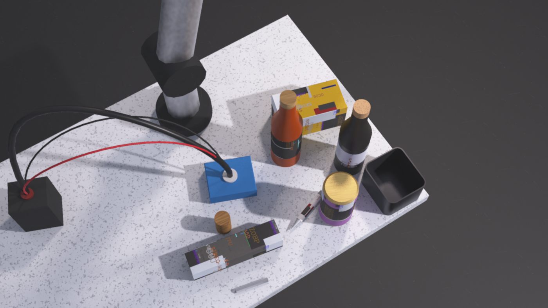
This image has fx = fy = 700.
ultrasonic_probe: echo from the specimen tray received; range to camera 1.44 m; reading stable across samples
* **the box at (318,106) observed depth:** 1.39 m.
